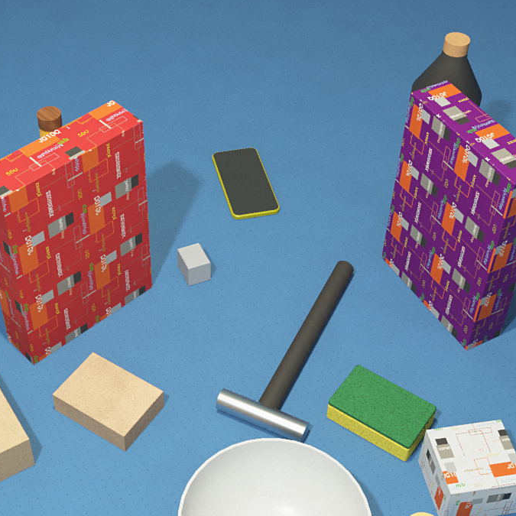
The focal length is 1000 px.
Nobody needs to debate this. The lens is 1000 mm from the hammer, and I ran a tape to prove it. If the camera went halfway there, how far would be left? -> 500 mm
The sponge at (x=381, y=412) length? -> 92 mm
